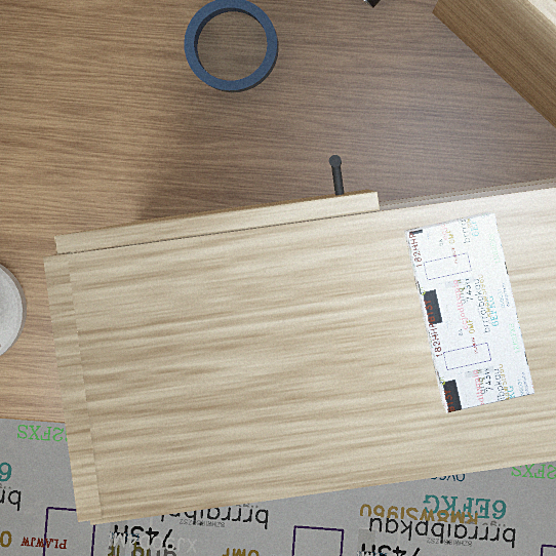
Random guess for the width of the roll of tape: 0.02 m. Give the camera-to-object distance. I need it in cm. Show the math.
Physical size ≈ 9.6 cm
Endpoints: (189, 66), (272, 24)
Size in pixels = √((272 − 189)² + (66 − 24)²) = 93 px
Focal length ≈ 1920 px
Depth = focal length × physical size / size in pixels = 1920 × 9.6 / 93 = 198.2 cm
